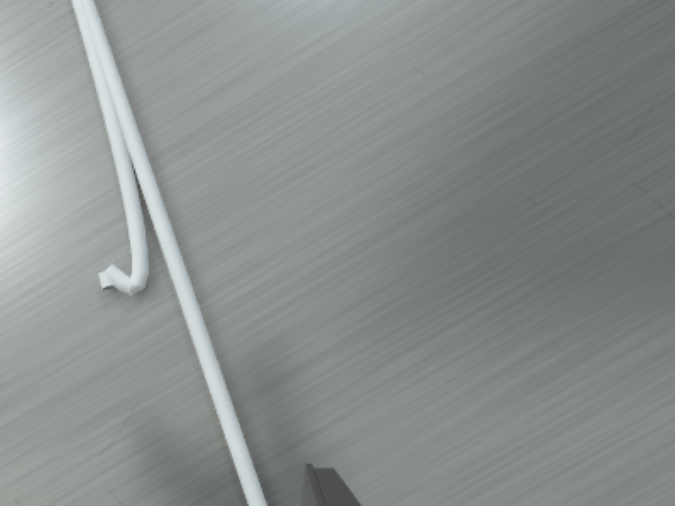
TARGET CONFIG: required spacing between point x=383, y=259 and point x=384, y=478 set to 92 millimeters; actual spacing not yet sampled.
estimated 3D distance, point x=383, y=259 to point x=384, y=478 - 69 millimeters.
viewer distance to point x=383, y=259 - 208 millimeters.
